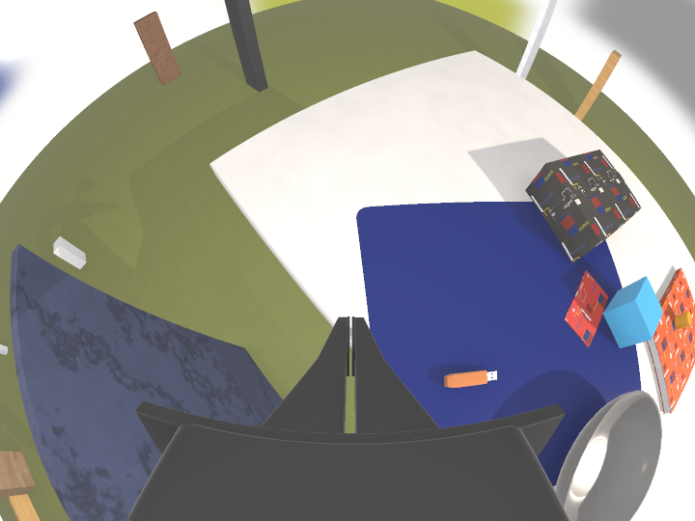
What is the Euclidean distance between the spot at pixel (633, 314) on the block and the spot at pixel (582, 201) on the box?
14.9 centimetres
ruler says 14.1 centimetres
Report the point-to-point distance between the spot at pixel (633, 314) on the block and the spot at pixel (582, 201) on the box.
14.1 centimetres
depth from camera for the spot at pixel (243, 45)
127.6 centimetres
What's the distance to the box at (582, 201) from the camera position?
22.2 centimetres
